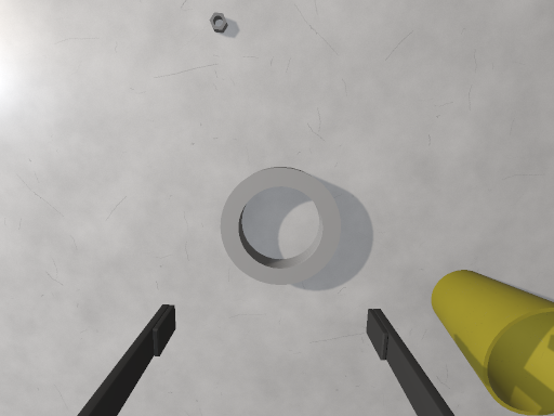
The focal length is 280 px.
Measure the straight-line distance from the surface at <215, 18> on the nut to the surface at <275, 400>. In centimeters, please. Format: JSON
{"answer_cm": 38.6}
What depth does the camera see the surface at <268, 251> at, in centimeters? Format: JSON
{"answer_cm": 28.4}
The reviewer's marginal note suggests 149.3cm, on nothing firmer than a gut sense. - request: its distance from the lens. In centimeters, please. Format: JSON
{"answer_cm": 28.4}
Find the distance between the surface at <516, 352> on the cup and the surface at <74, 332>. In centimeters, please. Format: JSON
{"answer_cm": 42.9}
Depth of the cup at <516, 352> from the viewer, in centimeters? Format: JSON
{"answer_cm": 24.7}
